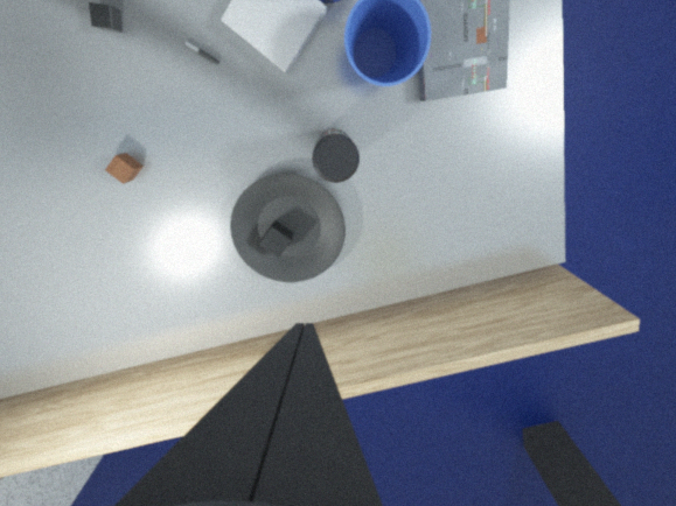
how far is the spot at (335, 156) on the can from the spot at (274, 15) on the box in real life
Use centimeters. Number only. 19.8
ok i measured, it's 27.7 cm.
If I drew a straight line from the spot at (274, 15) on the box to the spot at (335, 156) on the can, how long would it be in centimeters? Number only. 27.7
